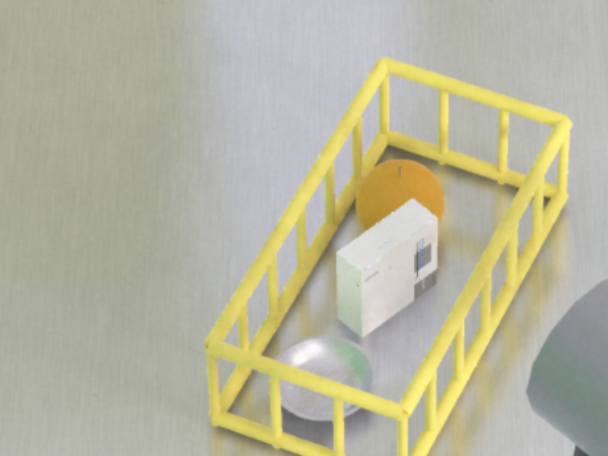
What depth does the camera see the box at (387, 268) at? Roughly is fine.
268cm.
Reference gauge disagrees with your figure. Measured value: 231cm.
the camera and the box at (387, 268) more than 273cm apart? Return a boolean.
False
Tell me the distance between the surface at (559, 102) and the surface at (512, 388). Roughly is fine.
25cm.
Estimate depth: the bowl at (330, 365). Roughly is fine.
232cm.
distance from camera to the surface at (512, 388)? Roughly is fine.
231cm.
